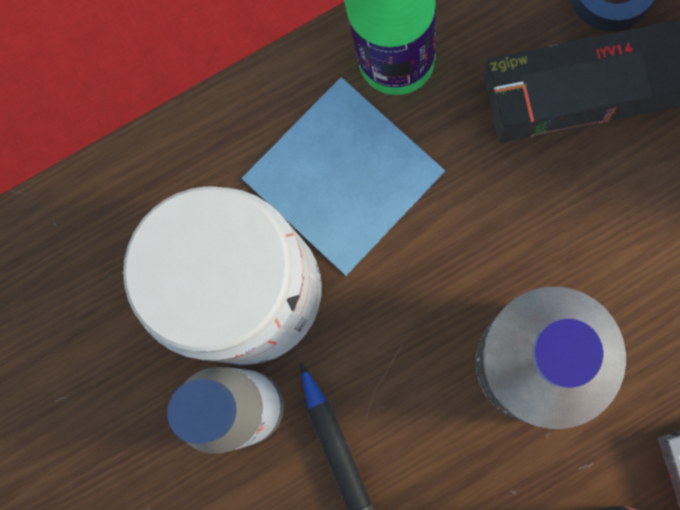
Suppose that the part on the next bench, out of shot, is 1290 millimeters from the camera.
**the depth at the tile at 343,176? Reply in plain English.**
Measured from the camera, the tile at 343,176 is 587 millimeters away.

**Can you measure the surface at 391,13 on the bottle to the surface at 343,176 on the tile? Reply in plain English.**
From the surface at 391,13 on the bottle to the surface at 343,176 on the tile it is 132 millimeters.

